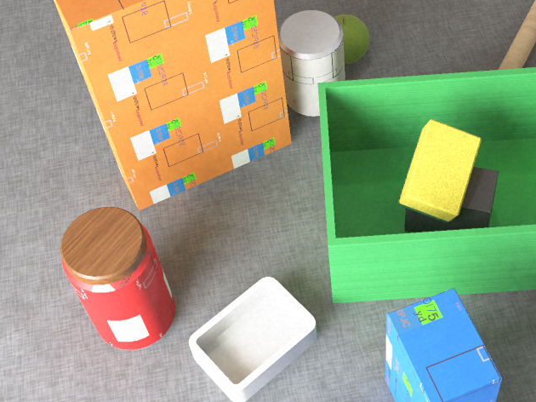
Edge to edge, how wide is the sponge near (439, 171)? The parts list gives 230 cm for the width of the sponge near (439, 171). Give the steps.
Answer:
230 cm can't be right, so I'll go by the picture.
Depth ≈ 97.8 cm
Endpoints: (411, 162), (468, 180)
Span in the image = √((468 − 411)² + (180 − 162)²) = 60 px
Focal length ≈ 970 px
Actual span = depth × span in the image / focal length = 97.8 × 60 / 970 = 6.0 cm
